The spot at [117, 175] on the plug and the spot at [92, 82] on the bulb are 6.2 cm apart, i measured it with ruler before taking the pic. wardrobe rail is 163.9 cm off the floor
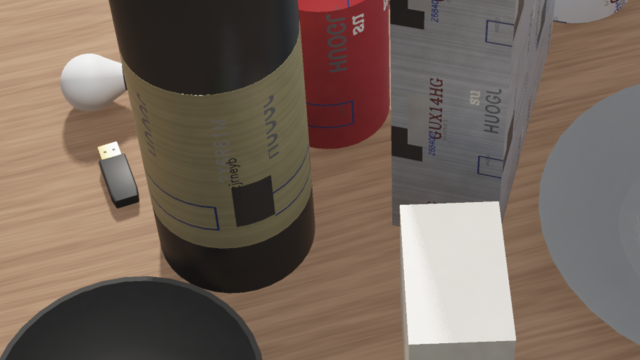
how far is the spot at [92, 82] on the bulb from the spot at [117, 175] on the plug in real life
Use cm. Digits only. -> 6.2
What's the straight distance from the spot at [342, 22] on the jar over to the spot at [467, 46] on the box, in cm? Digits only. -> 10
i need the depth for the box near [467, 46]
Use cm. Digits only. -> 66.3
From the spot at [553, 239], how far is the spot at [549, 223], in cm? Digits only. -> 1.1
